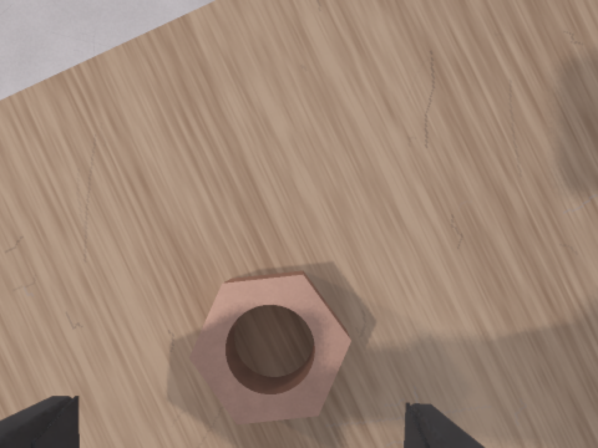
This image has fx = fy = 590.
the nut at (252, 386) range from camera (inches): 6.5
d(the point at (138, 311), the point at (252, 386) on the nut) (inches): 1.7
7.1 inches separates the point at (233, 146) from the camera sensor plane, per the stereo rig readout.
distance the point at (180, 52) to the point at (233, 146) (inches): 1.3
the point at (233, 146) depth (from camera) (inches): 7.1
